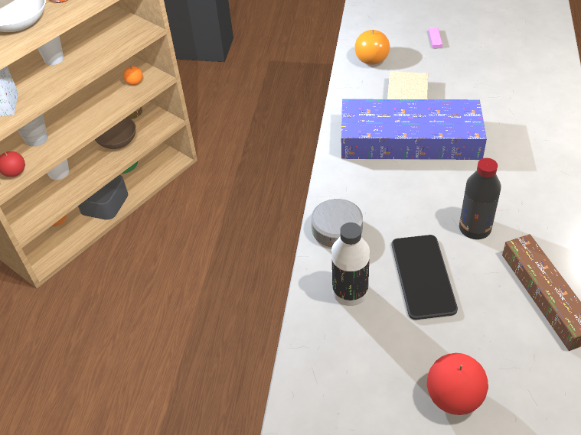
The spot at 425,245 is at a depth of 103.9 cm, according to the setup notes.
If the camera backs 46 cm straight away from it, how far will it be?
That would be 149.9 cm.
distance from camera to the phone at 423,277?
That's 100.2 cm.
